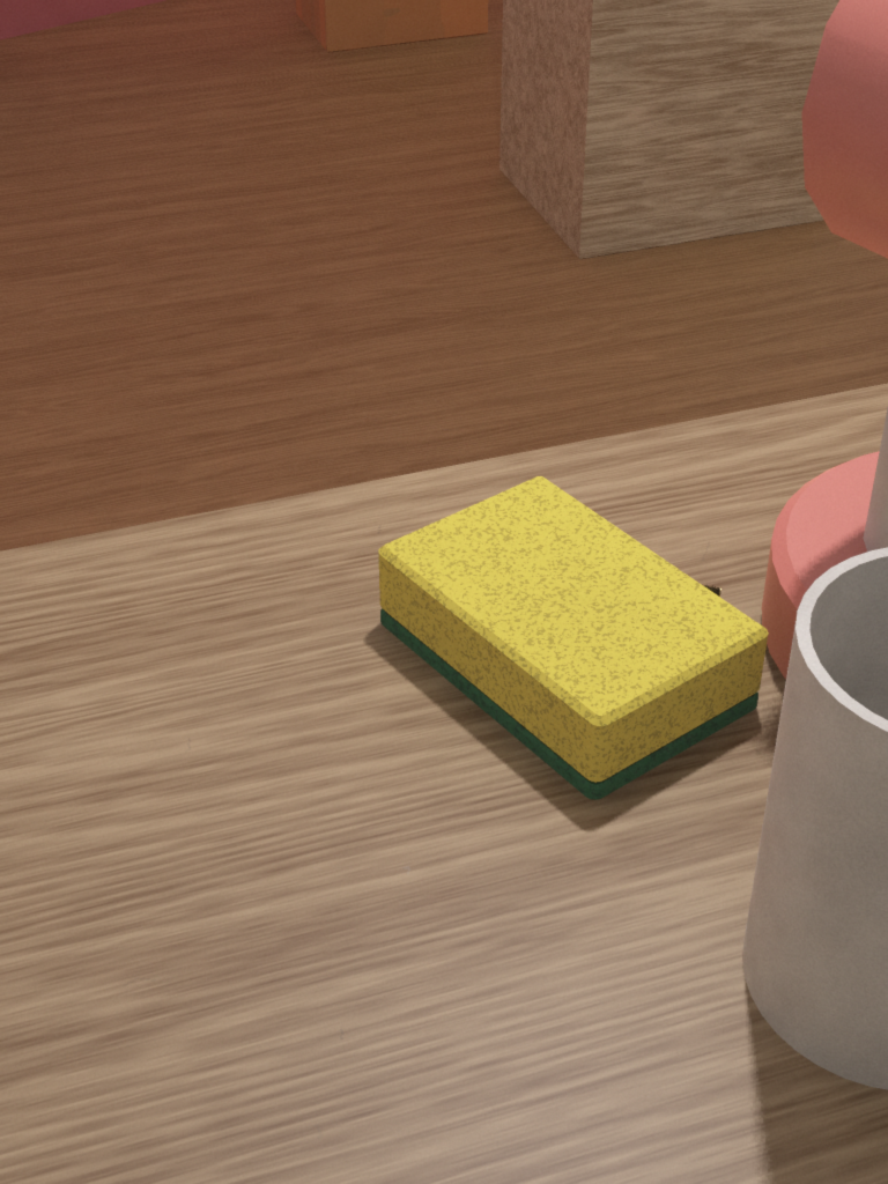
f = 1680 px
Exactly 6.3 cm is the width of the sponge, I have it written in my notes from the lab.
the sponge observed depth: 42.1 cm
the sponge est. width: 6.3 cm
